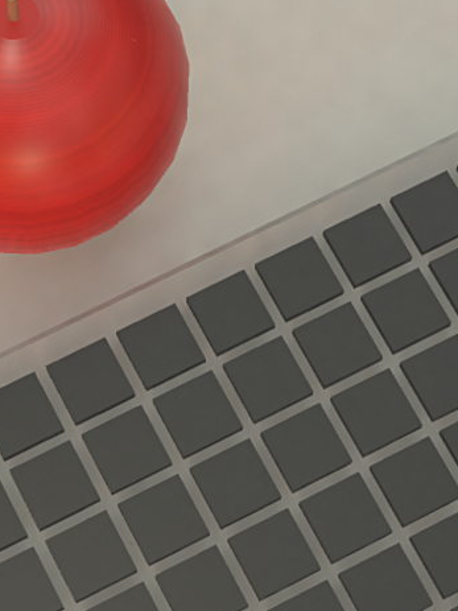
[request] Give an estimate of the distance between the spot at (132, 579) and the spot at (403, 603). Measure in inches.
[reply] Roughly 2.5 inches
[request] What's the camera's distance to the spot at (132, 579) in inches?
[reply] Roughly 19.6 inches
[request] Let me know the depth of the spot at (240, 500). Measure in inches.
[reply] Roughly 19.8 inches
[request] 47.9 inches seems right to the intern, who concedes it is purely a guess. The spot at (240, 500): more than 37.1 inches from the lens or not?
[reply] No
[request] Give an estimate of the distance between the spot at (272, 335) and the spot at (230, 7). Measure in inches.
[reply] Roughly 3.8 inches
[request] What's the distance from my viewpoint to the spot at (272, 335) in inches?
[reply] Roughly 20.4 inches
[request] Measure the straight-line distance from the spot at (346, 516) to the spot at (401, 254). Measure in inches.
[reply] Roughly 2.6 inches
